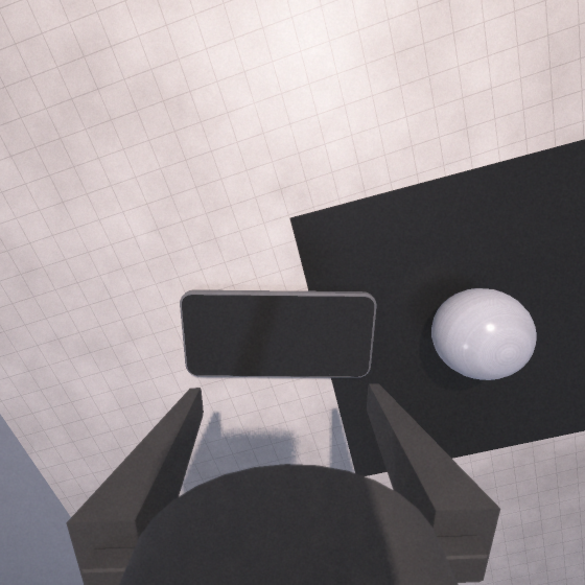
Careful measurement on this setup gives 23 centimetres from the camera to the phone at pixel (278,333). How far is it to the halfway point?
11.5 centimetres
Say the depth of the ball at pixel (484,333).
approximately 18.2 centimetres
